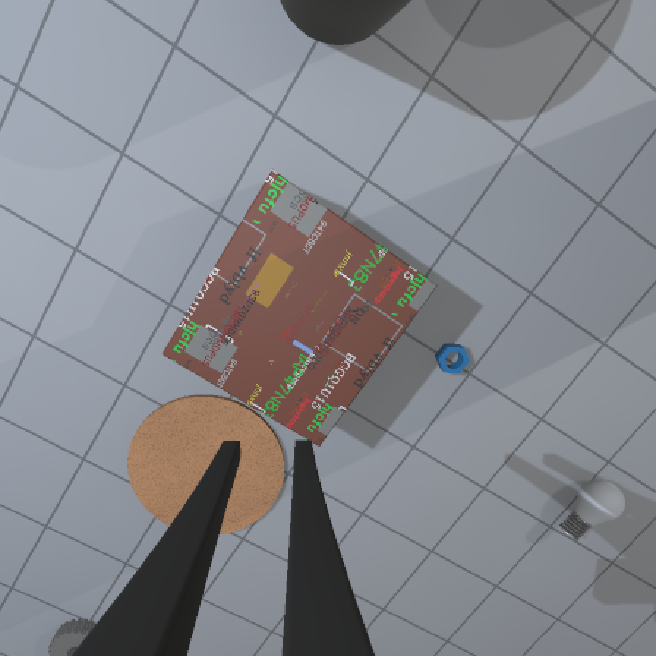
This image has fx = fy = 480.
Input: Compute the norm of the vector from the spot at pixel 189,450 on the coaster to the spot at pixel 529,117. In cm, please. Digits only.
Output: 26.6
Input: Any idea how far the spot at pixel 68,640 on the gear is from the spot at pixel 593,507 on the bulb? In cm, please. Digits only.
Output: 35.8
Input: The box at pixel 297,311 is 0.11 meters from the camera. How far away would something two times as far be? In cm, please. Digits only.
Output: 22
